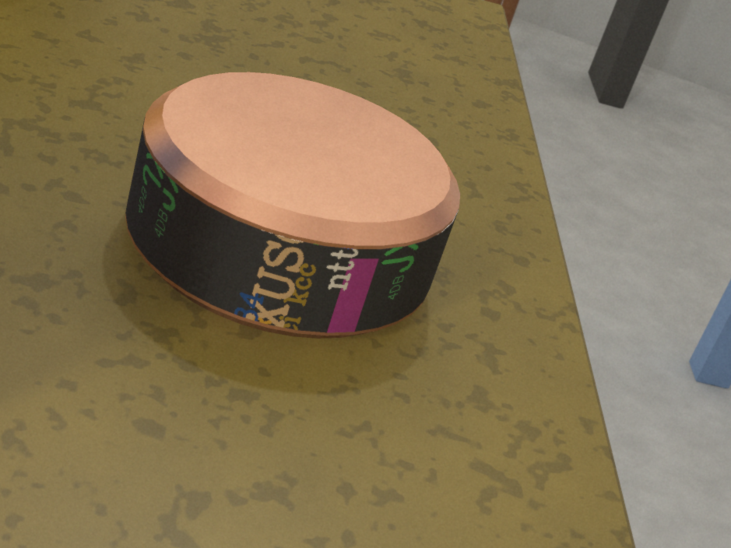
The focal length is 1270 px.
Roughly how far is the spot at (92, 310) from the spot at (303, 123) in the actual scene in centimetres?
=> 8 centimetres.
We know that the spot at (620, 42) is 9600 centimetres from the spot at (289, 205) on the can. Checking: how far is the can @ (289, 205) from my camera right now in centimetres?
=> 30 centimetres.
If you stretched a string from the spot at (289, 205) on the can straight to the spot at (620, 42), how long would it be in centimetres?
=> I think there's been a mix-up: it looks like 247 centimetres, not 9600 centimetres.
